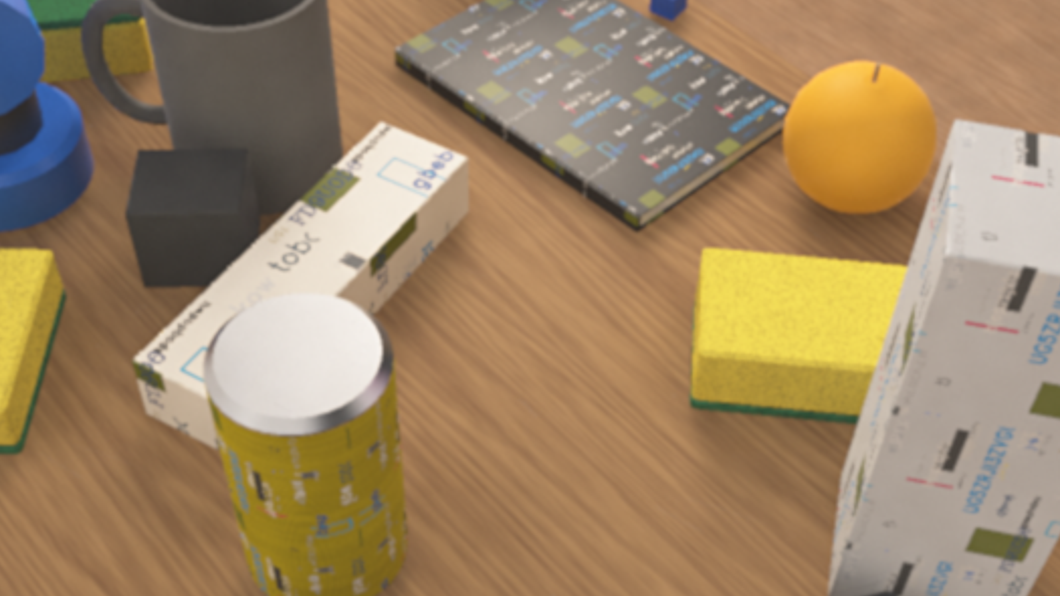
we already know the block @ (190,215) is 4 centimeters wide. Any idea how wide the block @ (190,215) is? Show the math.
Physical size ≈ 4.0 cm (from the question)
There's nothing to calculate: the width is 4.0 cm.
